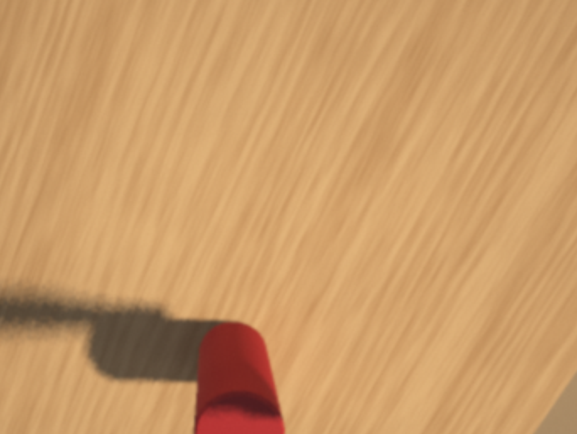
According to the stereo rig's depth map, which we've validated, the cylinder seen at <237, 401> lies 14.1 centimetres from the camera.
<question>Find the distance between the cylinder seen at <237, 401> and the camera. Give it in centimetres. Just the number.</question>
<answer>14.1</answer>
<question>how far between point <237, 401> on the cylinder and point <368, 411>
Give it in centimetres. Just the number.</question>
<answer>8.5</answer>
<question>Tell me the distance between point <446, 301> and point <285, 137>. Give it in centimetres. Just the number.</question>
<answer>8.4</answer>
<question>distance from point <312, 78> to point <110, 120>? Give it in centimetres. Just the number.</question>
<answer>6.9</answer>
